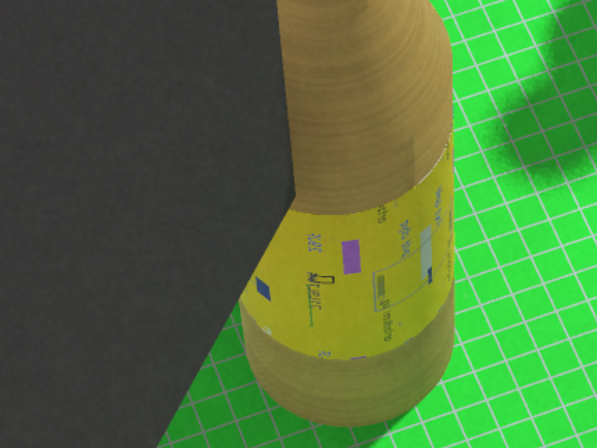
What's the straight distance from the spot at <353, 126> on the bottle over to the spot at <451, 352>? 15.1 centimeters.
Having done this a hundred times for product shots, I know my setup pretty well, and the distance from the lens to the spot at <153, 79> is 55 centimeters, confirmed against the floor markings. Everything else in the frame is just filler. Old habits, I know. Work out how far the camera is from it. 55 centimeters.
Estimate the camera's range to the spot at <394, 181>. 67.1 centimeters.
